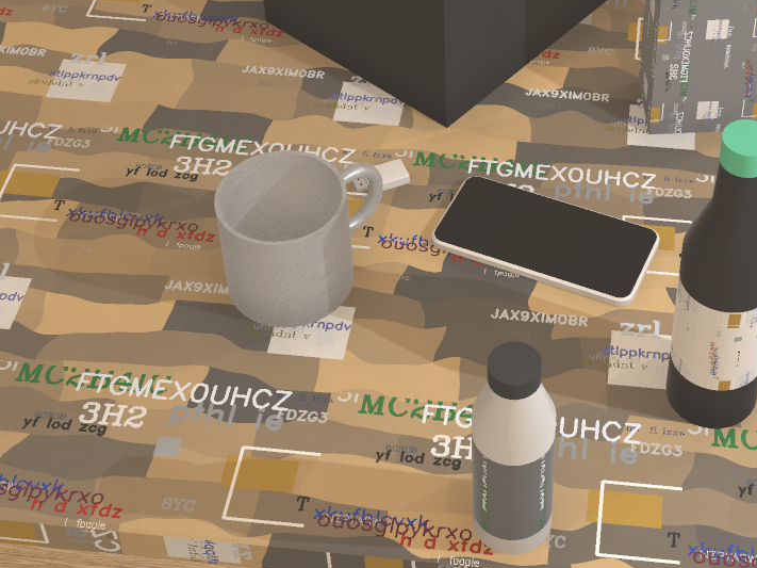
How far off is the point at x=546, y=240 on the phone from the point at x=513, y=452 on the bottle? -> Roughly 26.6 cm.
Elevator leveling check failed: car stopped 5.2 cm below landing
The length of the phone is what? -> Roughly 15.2 cm.
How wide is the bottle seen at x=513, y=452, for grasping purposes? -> Roughly 4.7 cm.
